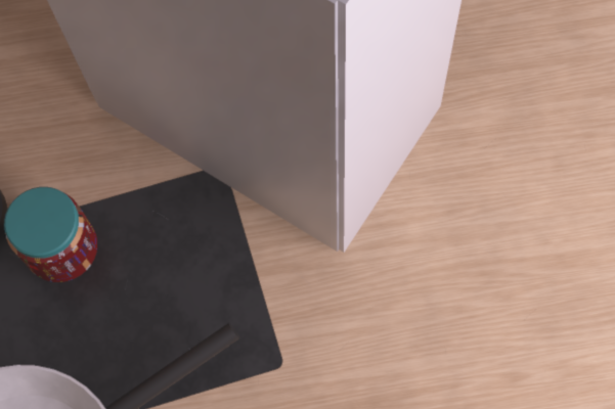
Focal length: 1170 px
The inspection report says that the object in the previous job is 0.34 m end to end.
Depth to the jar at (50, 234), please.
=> Its depth is about 1.3 m.
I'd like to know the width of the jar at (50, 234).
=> It measures about 0.12 m.
